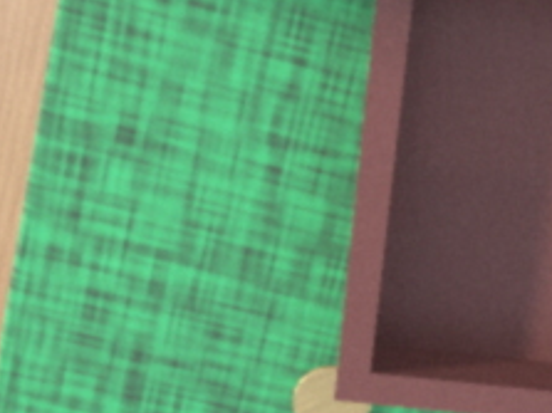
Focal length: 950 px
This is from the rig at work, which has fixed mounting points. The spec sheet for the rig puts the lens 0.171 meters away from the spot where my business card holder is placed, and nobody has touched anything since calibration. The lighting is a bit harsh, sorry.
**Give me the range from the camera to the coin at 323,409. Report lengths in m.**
approximately 0.256 meters

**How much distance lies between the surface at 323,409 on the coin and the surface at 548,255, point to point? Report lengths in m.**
approximately 0.073 meters

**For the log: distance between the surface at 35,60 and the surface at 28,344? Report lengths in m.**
approximately 0.638 meters

